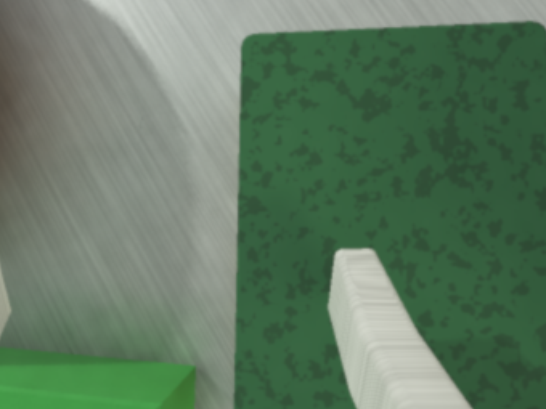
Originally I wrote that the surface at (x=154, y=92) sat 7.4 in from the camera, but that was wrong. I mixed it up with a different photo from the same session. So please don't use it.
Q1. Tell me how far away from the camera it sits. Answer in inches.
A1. I'd say 7.3 in.

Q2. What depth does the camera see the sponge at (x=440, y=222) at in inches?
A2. About 5.4 in from the camera.

